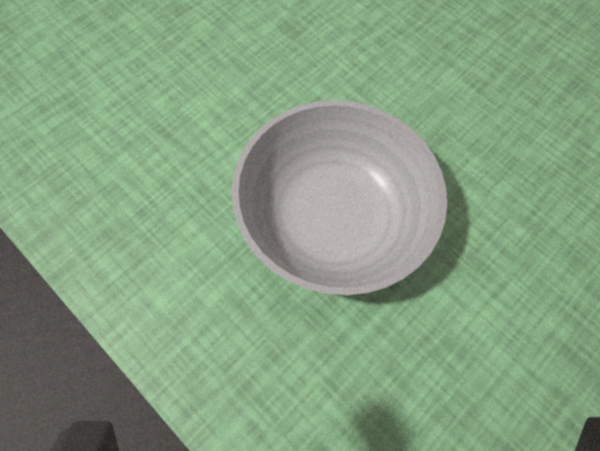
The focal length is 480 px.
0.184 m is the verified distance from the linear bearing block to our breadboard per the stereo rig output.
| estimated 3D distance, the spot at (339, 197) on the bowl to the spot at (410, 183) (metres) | 0.035 |
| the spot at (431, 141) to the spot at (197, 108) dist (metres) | 0.127 |
